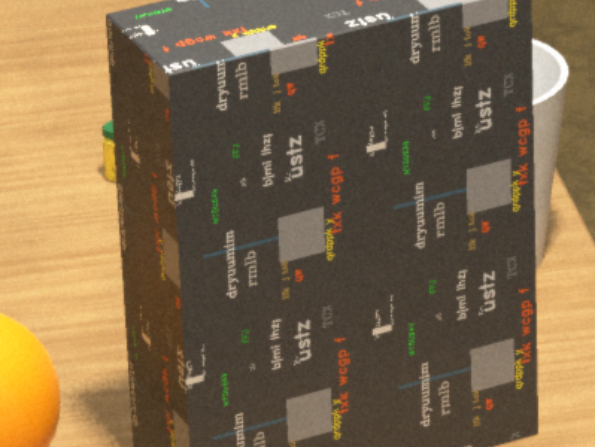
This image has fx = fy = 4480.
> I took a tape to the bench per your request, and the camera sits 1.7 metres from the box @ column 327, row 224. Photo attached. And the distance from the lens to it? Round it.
1.7 metres.
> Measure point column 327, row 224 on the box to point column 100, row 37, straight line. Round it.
0.4 metres.
